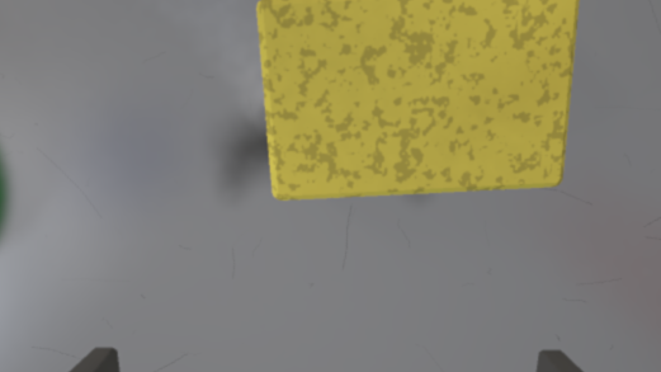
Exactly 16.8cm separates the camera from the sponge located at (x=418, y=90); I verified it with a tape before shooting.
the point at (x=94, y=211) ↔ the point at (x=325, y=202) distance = 9.9cm.
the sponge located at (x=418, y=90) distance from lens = 16.8cm.
